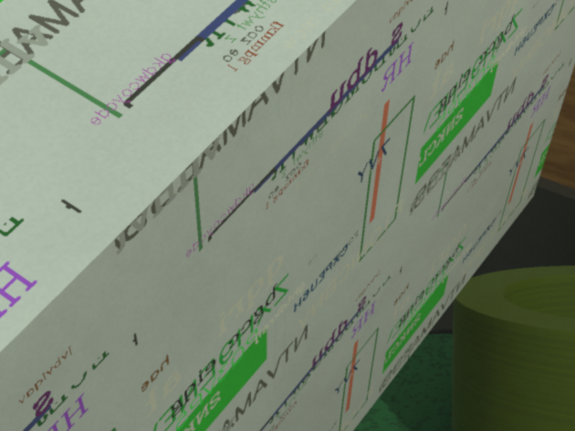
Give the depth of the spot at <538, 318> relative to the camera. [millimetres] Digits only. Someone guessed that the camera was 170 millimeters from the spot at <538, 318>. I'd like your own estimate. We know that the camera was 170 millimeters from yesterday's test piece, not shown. 368
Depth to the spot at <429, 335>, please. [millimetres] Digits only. 478
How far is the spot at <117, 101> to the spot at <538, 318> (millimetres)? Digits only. 238
